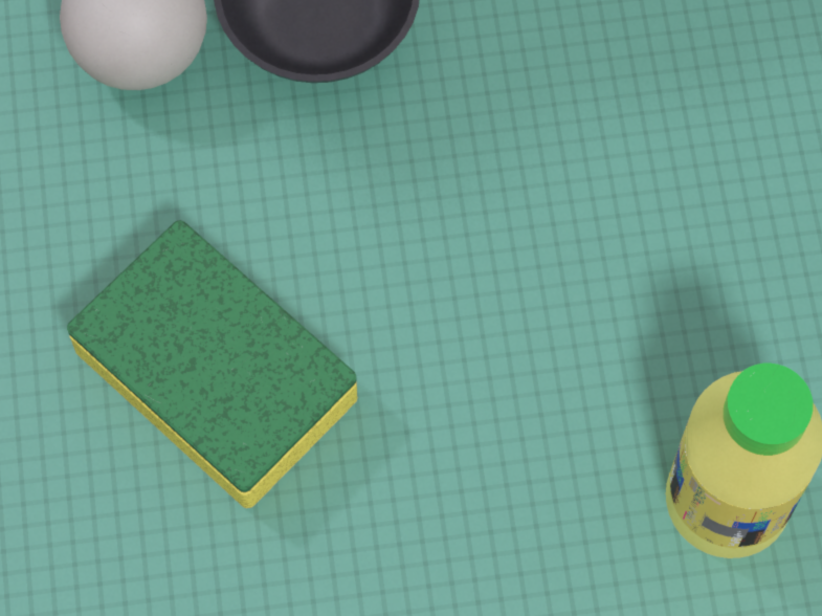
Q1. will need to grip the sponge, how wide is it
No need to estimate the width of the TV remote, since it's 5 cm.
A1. ~6.7 cm.

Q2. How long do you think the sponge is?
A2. ~10.2 cm.

